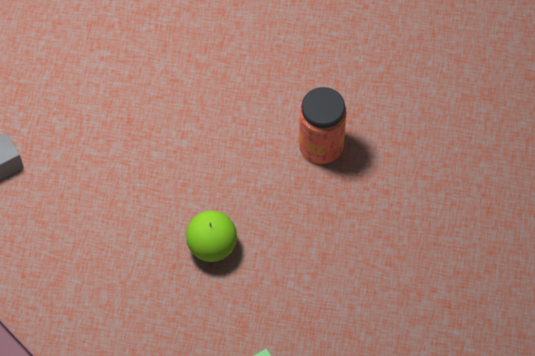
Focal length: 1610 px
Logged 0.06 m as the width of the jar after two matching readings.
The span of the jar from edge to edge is 0.06 m.
